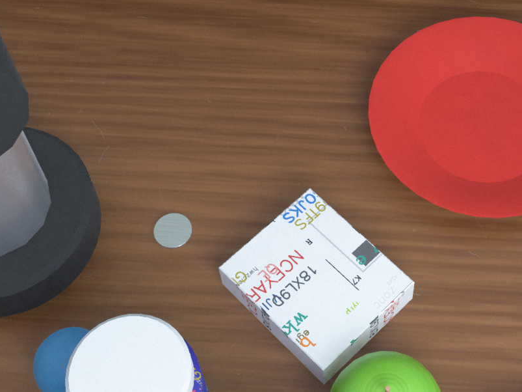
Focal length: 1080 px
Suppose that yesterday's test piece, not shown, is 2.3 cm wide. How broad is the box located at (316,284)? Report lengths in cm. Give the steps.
Depth ≈ 65.0 cm
Edge pixels: (264, 228), (372, 336)
Size in pixels = √((372 − 264)² + (336 − 228)²) = 153 px
Real size = depth × size in pixels / focal length = 65.0 × 153 / 1080 = 9.2 cm
